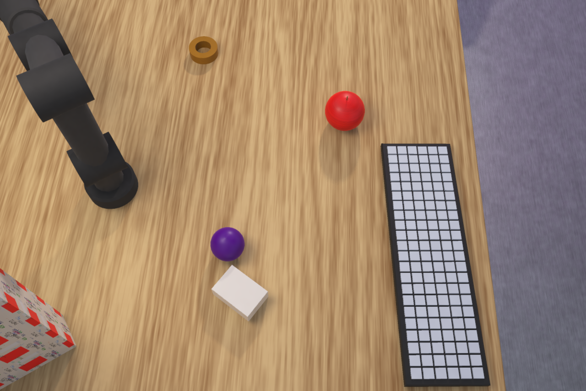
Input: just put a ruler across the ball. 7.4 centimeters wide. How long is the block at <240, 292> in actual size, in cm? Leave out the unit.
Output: 10.5
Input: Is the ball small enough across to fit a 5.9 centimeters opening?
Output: No.
